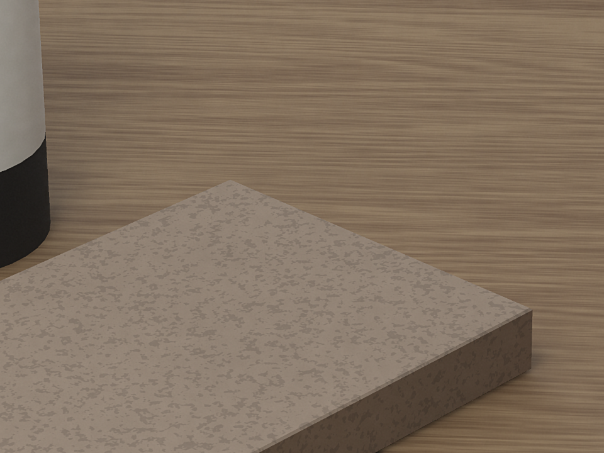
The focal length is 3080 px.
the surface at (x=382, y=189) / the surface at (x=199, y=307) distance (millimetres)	164
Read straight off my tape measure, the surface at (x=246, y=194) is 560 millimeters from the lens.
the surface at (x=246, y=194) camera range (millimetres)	560
